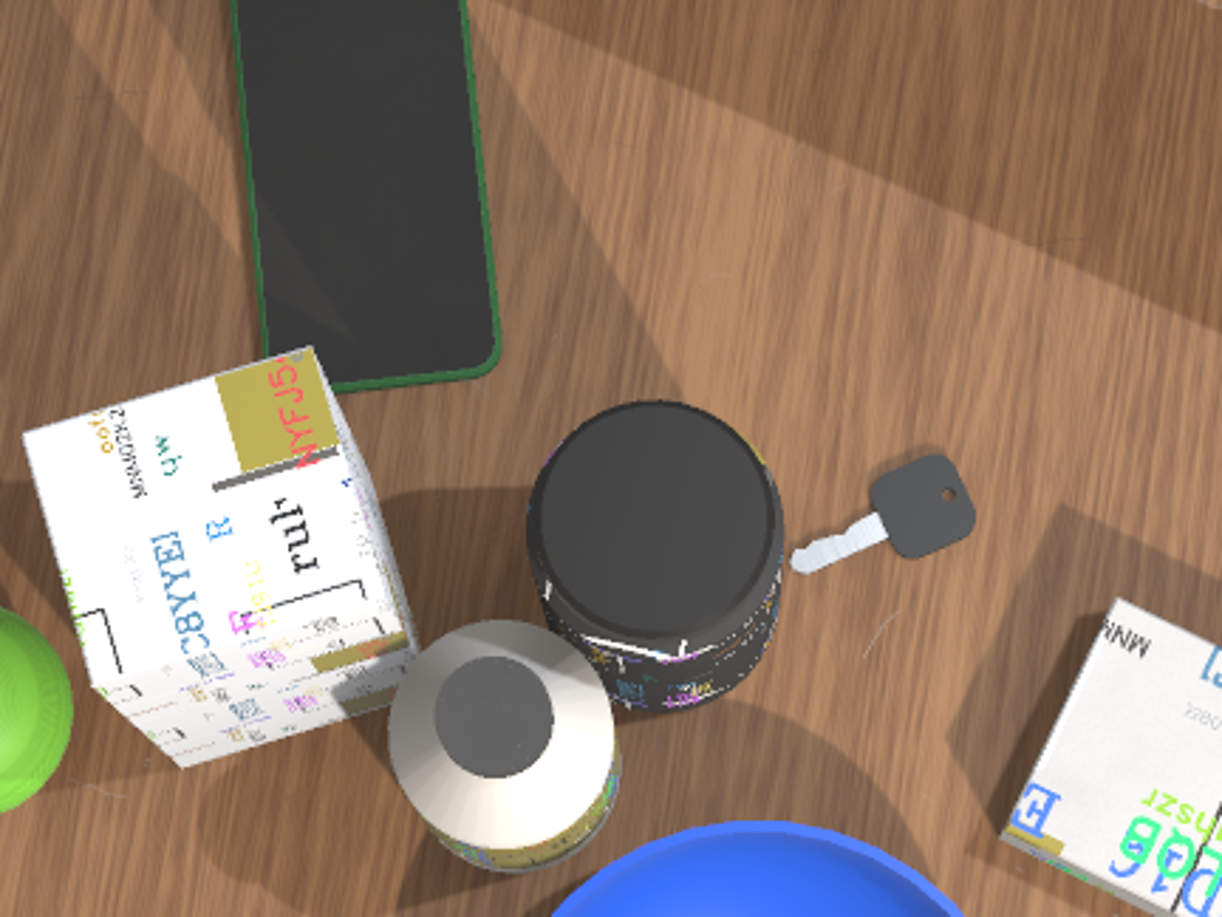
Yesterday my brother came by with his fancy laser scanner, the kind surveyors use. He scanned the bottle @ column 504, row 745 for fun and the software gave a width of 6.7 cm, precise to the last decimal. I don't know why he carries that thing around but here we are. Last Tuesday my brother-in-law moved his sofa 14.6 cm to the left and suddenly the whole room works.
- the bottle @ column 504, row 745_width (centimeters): 6.7
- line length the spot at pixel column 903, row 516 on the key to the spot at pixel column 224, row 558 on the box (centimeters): 30.7
